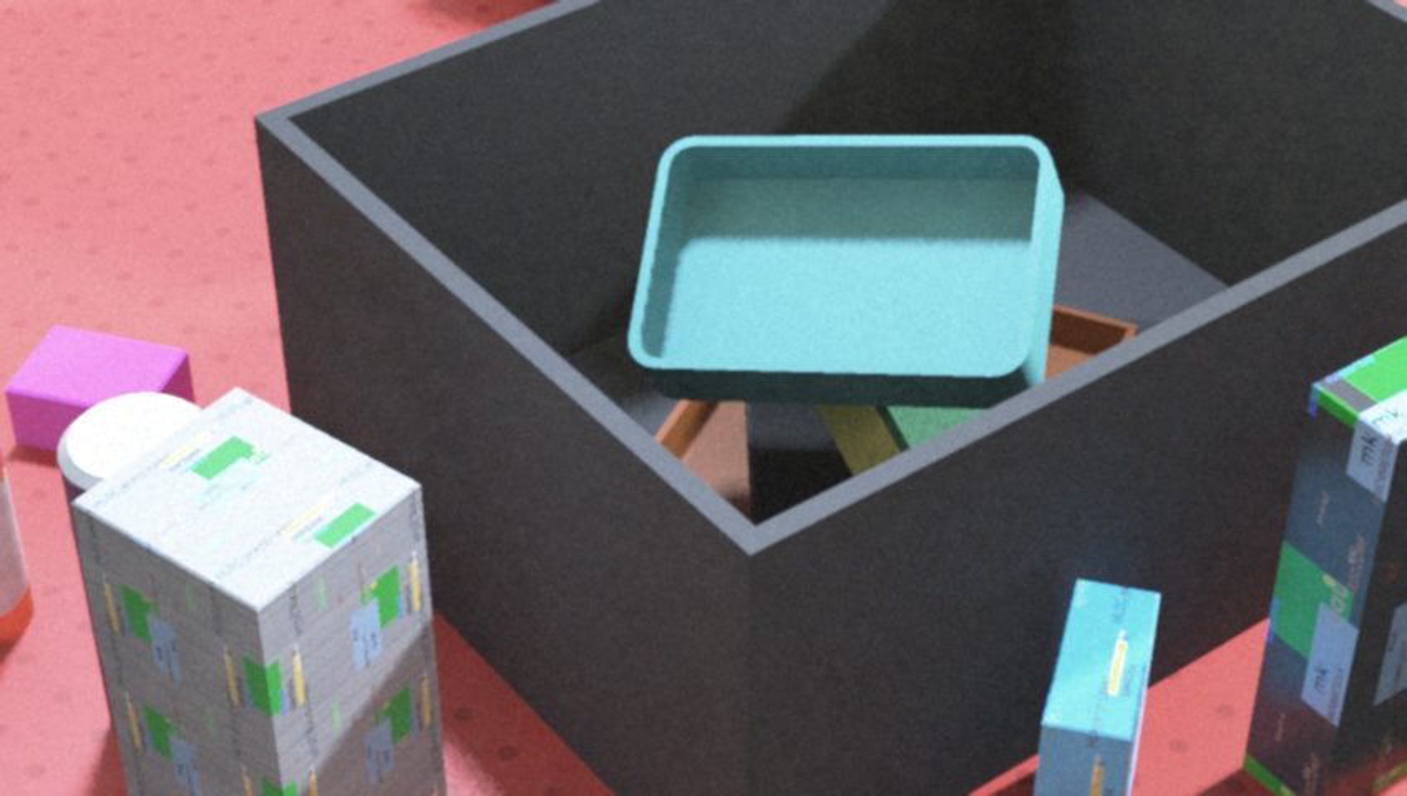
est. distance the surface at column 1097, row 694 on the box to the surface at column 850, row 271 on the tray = 19.9 cm
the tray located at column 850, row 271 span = 15 cm
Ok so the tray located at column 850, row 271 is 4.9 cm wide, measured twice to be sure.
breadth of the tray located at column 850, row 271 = 4.9 cm
